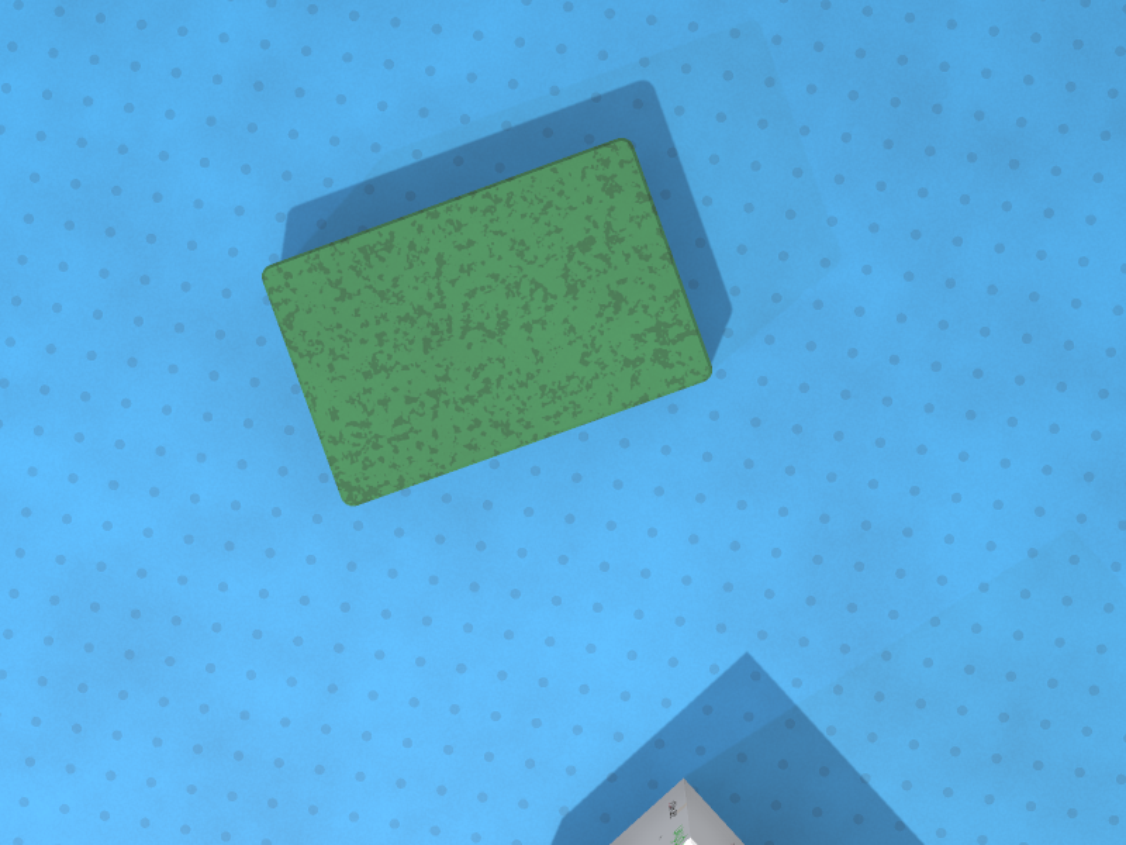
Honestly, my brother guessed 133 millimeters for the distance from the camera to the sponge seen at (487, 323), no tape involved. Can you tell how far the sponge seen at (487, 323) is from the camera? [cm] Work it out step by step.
Real size ≈ 7.2 cm
Edges: (443, 201), (531, 442)
Size in pixels = sqrt((531 - 443)^2 + (442 - 201)^2) = 257 px
Focal length ≈ 2040 px
Depth = focal length * real size / size in pixels = 2040 * 7.2 / 257 = 57.2 cm
